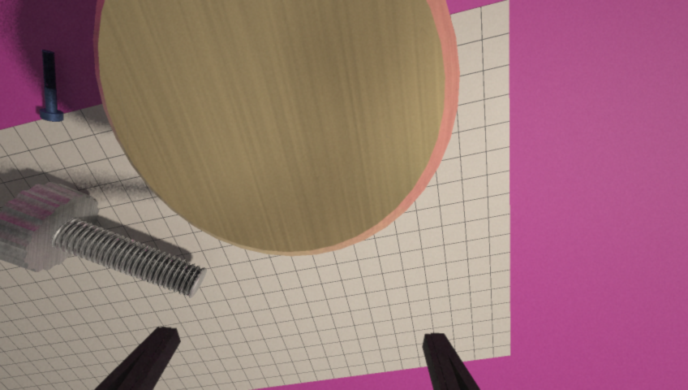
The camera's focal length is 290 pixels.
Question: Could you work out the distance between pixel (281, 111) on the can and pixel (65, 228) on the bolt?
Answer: 7.2 inches

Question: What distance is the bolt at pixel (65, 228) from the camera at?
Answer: 6.4 inches

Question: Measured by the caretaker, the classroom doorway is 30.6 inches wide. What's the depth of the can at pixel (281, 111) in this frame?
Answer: 2.2 inches

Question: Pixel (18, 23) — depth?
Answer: 5.9 inches

